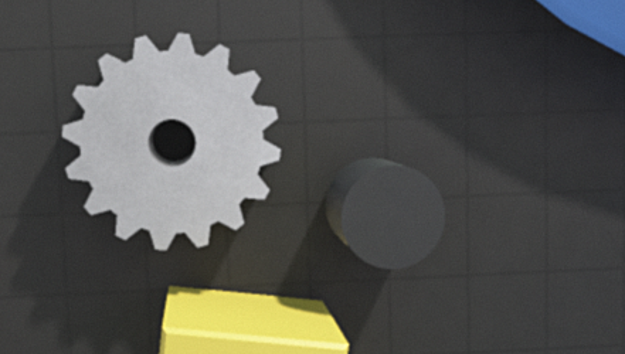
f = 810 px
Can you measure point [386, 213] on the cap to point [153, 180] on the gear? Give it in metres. 0.054 m
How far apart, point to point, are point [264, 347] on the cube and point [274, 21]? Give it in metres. 0.081 m
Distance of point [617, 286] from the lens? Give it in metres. 0.221 m
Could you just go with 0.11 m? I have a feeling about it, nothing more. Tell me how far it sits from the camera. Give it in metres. 0.221 m
